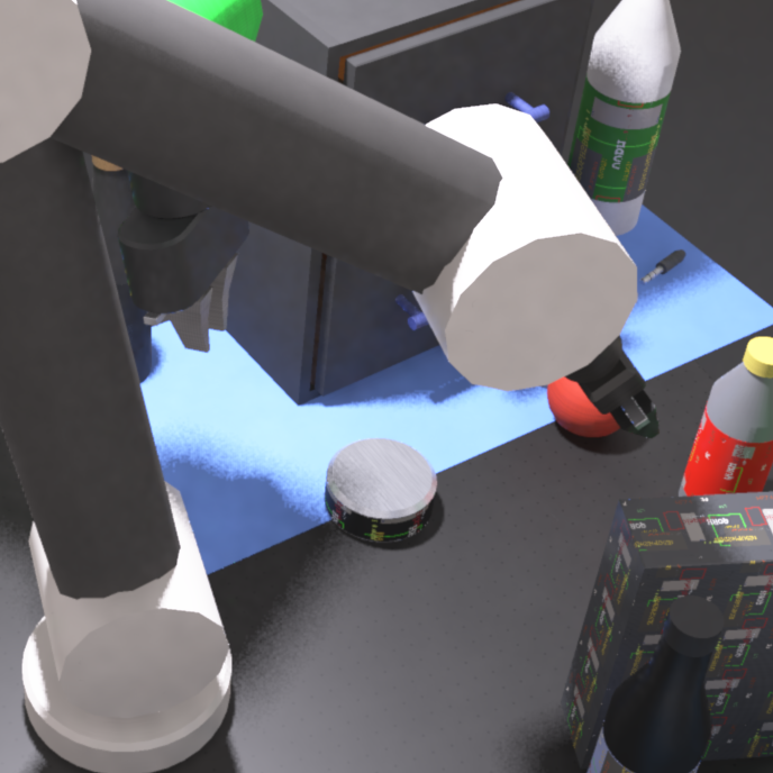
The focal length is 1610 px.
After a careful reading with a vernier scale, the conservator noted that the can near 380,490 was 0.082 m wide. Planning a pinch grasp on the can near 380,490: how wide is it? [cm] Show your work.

Real size ≈ 8.2 cm (from the question)
No estimate is needed, so the answer is 8.2 cm.
